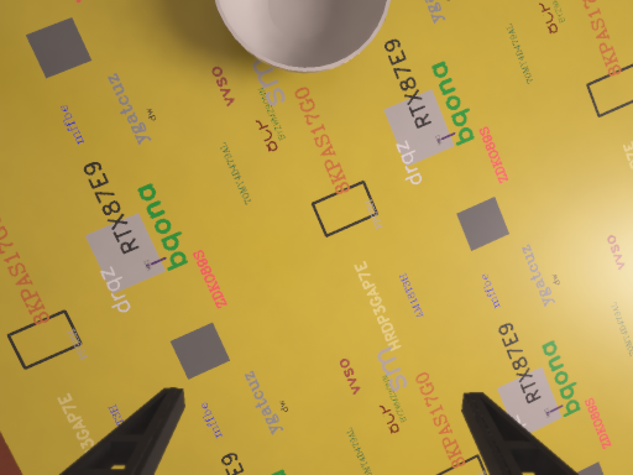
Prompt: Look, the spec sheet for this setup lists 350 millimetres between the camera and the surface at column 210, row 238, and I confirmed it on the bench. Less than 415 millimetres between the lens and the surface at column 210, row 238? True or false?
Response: true

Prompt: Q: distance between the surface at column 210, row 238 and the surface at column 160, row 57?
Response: 148 millimetres

